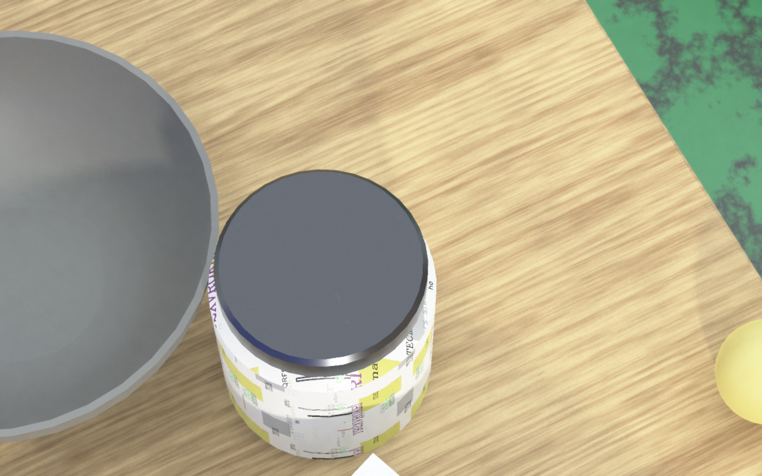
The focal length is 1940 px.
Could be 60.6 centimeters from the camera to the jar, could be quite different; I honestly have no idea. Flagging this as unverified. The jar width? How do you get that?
Depth ≈ 72.6 cm
Opposite edges: (210, 309), (434, 319)
Size in the image = √((434 - 210)² + (319 - 309)²) = 224 px
Physical size = depth · size in the image / focal length = 72.6 · 224 / 1940 = 8.4 cm
